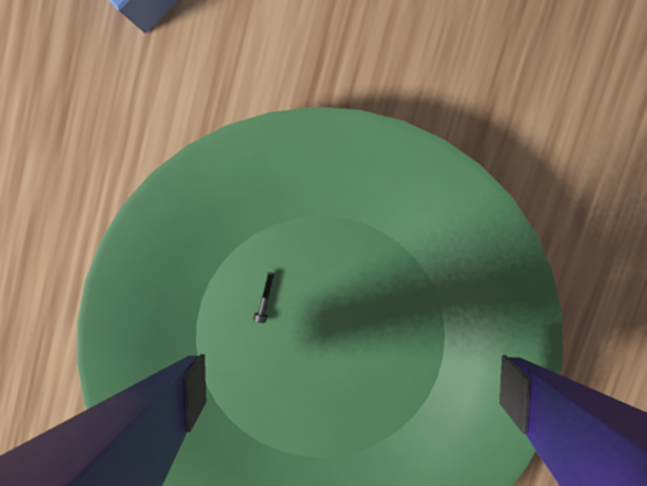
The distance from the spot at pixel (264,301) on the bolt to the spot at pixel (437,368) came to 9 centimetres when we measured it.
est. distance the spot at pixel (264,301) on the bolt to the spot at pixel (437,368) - 9 centimetres
